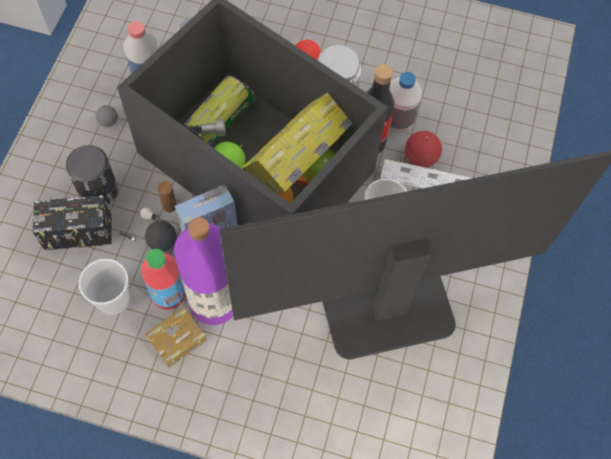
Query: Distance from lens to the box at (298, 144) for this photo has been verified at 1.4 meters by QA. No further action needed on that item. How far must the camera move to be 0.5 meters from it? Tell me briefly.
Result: That comes to 0.9 meters.
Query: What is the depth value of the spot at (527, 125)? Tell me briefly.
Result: The scene depth at the spot at (527, 125) is 1.64 meters.
